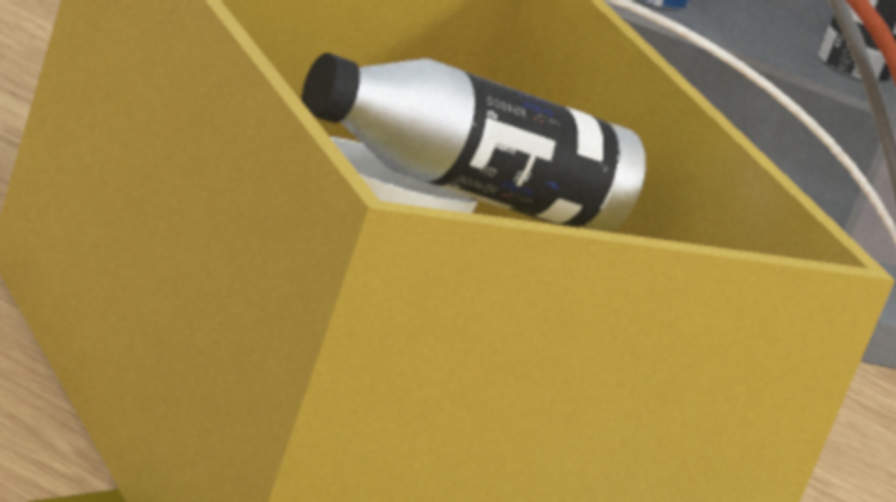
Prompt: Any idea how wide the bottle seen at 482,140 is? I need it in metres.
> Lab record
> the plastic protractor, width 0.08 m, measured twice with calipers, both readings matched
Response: 0.05 m.

